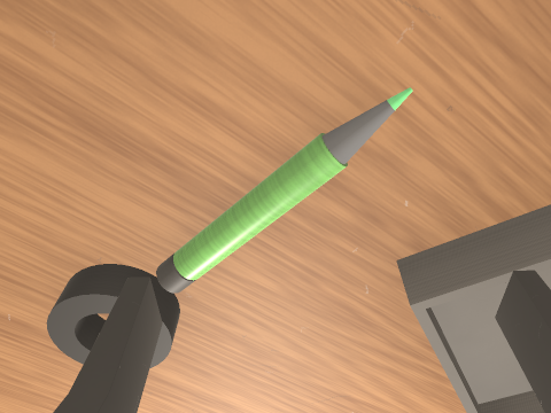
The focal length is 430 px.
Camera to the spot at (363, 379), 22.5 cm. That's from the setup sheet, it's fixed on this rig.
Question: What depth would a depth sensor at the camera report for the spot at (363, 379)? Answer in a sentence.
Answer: That's given as 22.5 cm.

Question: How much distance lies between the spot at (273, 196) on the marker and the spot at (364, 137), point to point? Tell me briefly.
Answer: 3.6 cm

